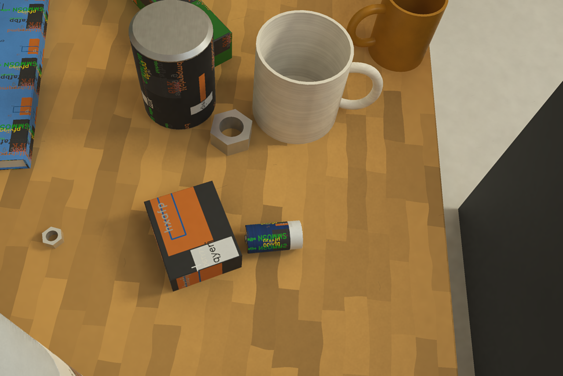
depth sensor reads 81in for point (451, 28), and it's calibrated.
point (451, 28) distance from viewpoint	81in
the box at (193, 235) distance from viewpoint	24in
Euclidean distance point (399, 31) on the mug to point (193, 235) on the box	15in
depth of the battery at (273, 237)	25in
